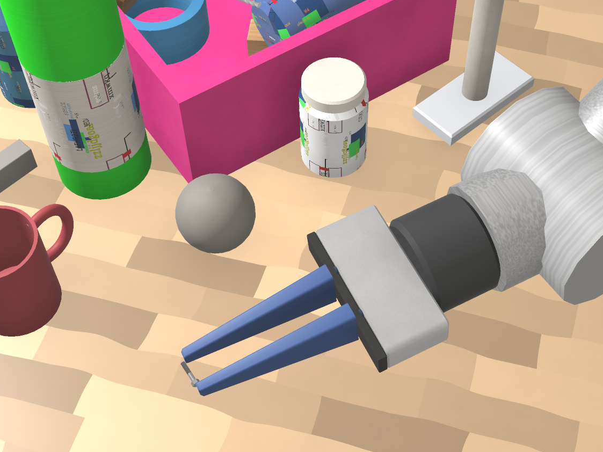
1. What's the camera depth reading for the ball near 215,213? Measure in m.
0.841 m
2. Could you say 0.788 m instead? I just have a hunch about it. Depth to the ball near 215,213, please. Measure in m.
0.841 m
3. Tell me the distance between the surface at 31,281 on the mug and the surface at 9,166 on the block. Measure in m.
0.166 m
